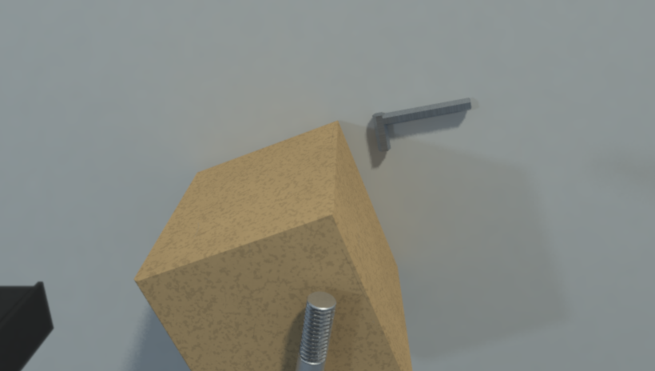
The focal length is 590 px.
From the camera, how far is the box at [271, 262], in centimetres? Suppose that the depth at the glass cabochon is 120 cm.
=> 19.6 centimetres.
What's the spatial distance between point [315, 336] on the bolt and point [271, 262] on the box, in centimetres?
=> 2.8 centimetres.
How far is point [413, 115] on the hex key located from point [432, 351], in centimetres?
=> 13.9 centimetres.
